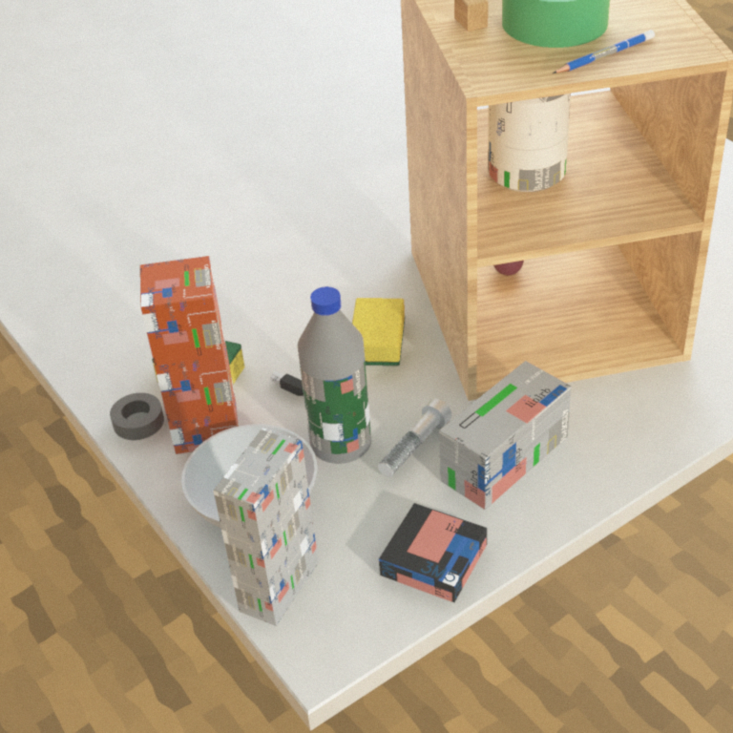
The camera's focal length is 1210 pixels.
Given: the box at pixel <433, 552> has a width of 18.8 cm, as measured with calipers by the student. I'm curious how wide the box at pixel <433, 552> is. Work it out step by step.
True size ≈ 18.8 cm (your figure)
There's nothing to calculate: the width is 18.8 cm.
